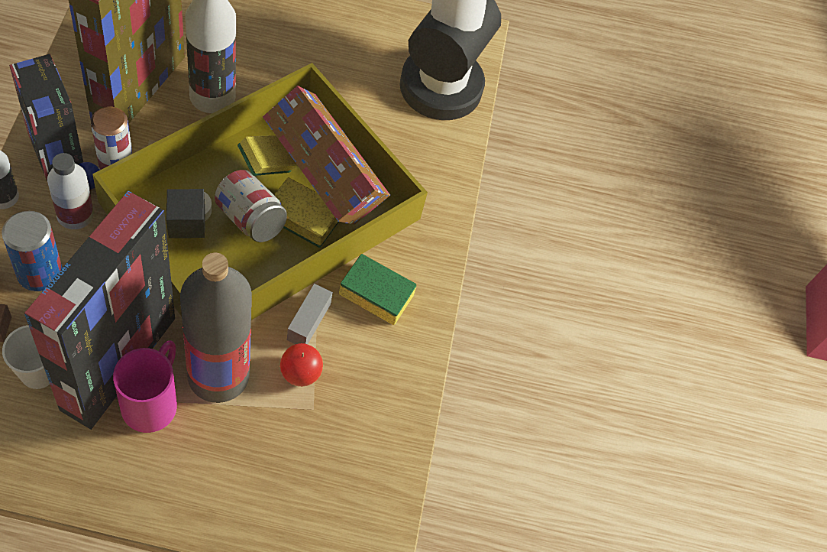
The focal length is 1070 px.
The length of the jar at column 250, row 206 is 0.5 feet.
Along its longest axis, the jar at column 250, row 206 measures 0.5 feet.
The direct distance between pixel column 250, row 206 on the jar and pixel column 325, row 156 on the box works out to 0.6 feet.
